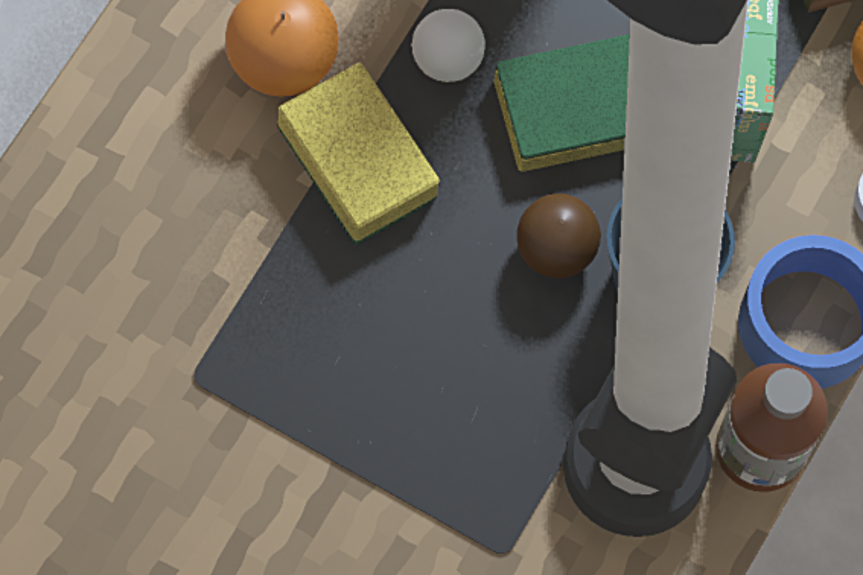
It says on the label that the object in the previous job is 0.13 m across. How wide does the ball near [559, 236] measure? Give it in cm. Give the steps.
Depth ≈ 240.0 cm
Endpoints: (529, 265), (588, 206)
Apparent span = √((588 - 529)² + (265 - 206)²) = 83 px
Focal length ≈ 3600 px
Real span = depth × apparent span / focal length = 240.0 × 83 / 3600 = 5.5 cm
